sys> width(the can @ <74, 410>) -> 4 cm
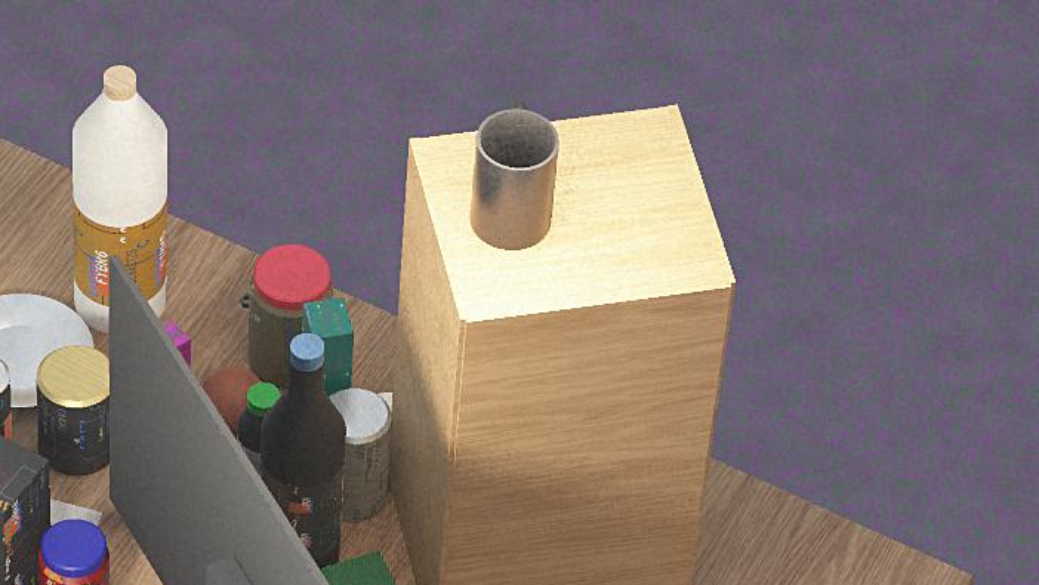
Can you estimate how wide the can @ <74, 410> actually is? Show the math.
Actual size ≈ 4.0 cm (given)
No estimate is needed, so the answer is 4.0 cm.
